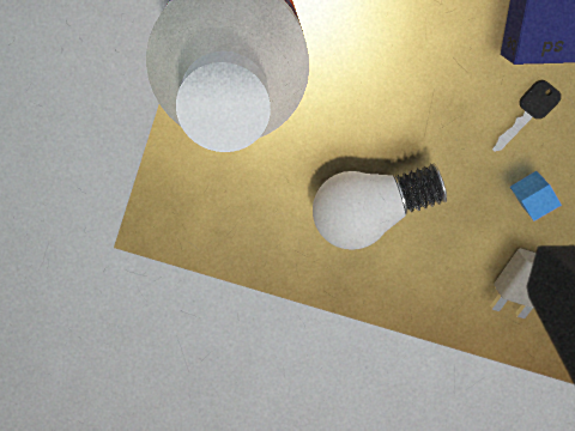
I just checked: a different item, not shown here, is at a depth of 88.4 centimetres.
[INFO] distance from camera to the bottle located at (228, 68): 17.1 centimetres
